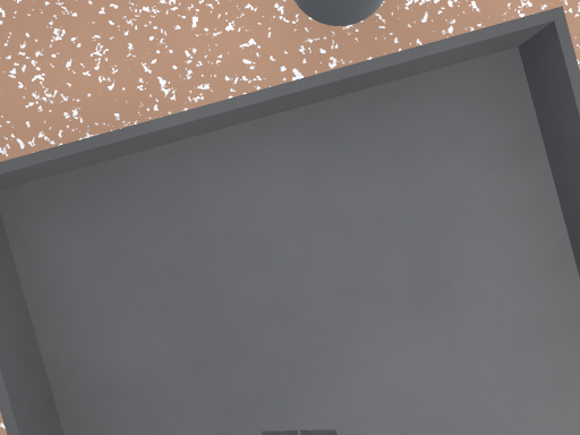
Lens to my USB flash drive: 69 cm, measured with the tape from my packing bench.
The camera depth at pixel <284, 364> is 20 cm.
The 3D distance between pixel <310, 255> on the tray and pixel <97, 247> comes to 11 cm.
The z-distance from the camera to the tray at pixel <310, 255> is 20 cm.
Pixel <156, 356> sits 20 cm from the camera.
